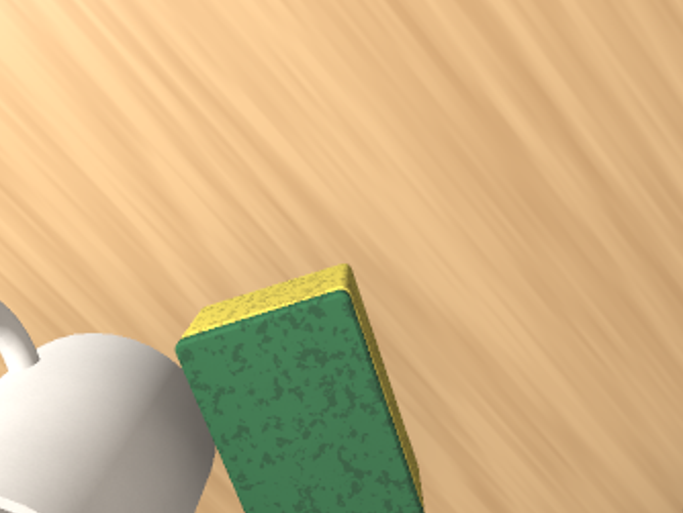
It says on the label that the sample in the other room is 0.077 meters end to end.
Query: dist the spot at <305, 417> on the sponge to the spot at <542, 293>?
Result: about 0.093 meters
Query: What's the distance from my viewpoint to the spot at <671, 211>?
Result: about 0.231 meters
